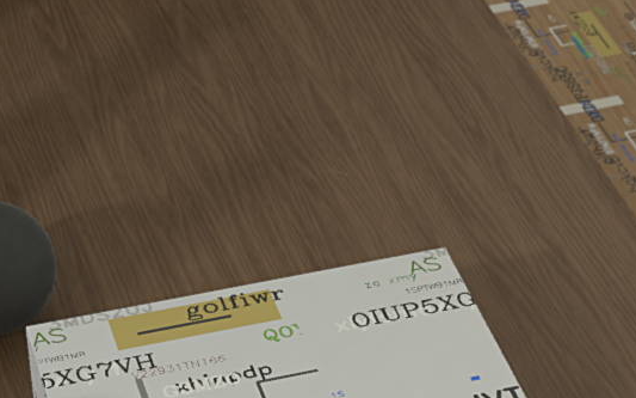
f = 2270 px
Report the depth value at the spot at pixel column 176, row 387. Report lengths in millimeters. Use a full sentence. The camera sees the spot at pixel column 176, row 387 at a depth of 1027 mm.
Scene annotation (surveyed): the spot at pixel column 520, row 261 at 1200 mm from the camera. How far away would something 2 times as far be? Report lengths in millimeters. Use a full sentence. Going by the figure you gave, it's 2400 mm.
